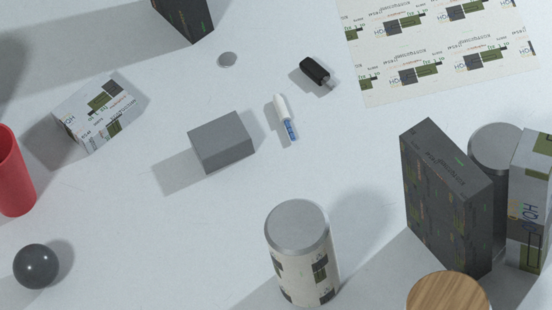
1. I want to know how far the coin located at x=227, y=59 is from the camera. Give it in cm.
About 146.6 cm.
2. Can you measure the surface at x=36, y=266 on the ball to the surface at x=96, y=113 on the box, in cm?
About 22.1 cm.
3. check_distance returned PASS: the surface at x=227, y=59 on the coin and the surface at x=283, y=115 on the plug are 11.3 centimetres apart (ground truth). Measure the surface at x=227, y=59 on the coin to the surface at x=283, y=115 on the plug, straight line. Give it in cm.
11.3 cm.
